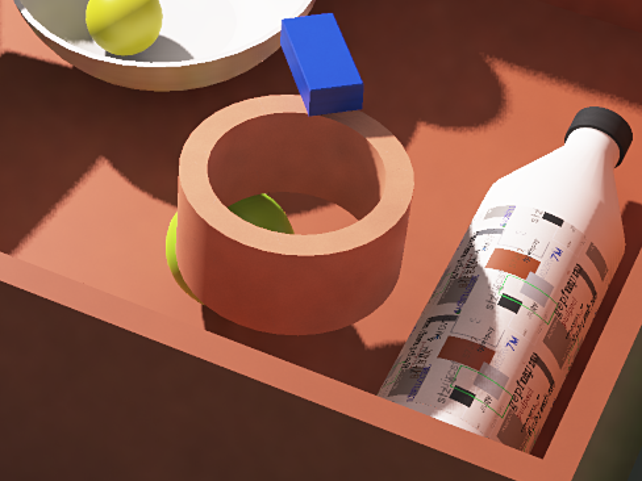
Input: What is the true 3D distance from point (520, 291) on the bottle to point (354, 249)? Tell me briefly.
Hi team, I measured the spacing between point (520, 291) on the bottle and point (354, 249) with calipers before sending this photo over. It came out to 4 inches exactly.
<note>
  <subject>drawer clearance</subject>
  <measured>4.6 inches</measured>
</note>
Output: According to the information above, 4 inches.
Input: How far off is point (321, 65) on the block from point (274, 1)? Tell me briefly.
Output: I get 9 inches.
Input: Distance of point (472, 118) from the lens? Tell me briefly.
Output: That's 46 inches.
